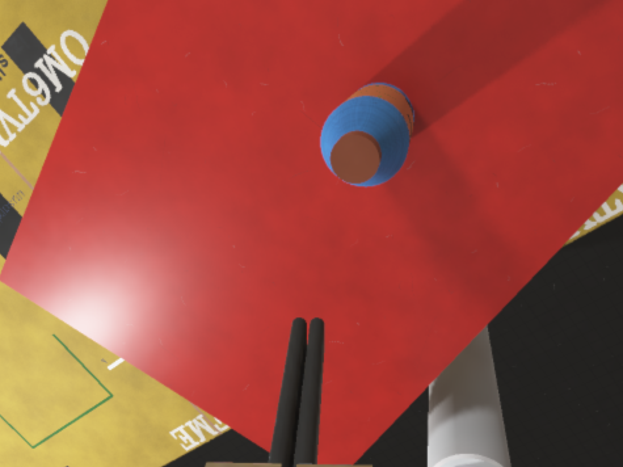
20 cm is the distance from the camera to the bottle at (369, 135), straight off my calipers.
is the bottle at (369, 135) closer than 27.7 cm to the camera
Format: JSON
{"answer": true}
